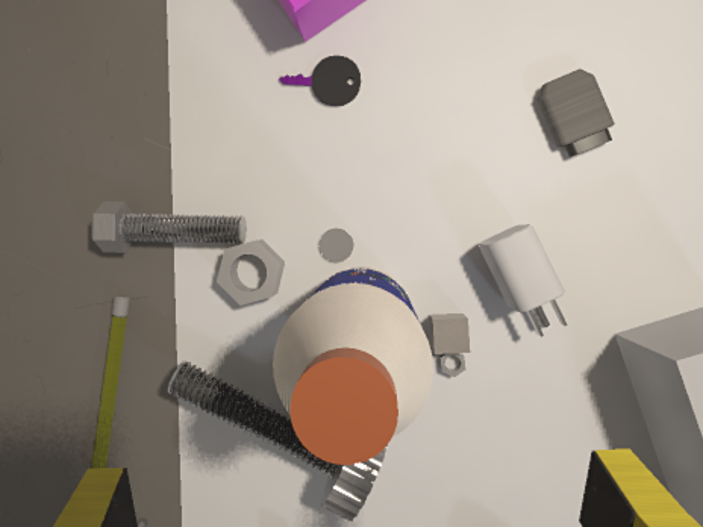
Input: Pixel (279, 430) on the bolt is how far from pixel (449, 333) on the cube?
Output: 102 mm.
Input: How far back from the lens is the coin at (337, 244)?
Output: 328 mm.
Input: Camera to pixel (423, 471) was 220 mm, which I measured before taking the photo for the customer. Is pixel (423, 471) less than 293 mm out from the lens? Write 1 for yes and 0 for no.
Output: 1
